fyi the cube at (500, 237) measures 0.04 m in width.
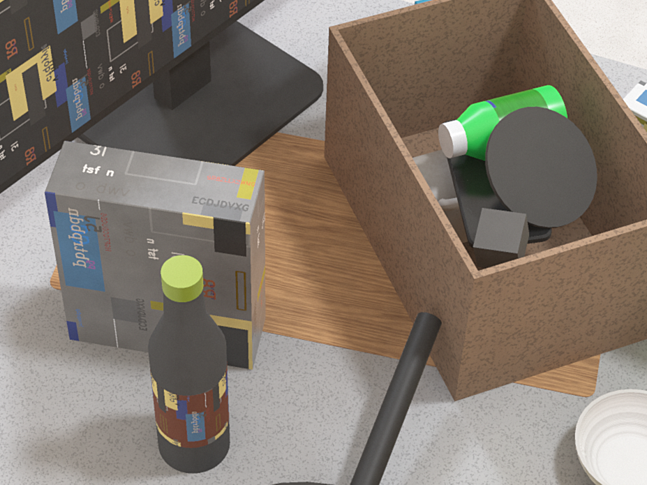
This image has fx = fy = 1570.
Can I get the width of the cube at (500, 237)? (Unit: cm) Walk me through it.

Actual span = 4.0 cm (given)
No estimate is needed, so the answer is 4.0 cm.
